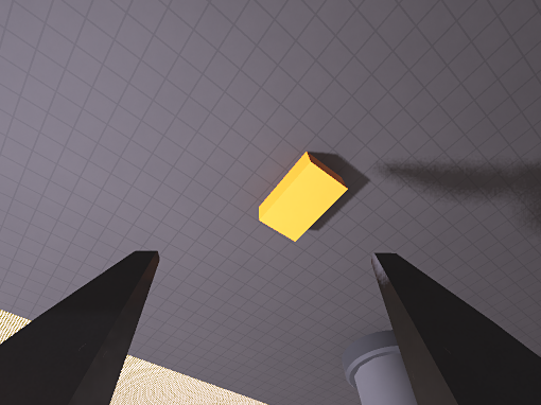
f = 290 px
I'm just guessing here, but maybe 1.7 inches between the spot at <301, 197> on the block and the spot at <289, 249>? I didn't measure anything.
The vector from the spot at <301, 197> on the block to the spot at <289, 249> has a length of 2.4 inches.
